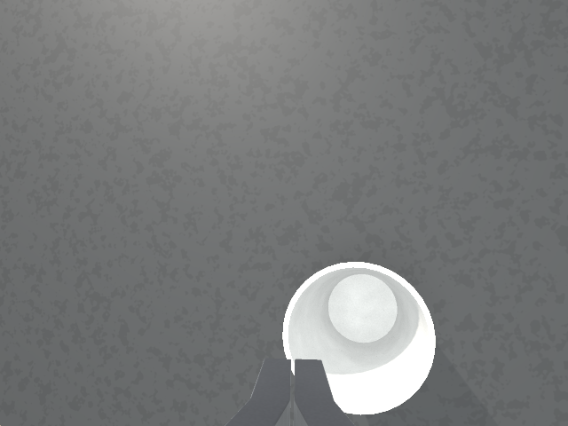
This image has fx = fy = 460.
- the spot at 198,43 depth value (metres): 0.389
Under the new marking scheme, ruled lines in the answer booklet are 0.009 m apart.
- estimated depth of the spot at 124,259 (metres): 0.394
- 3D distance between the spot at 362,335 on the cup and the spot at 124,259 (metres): 0.208
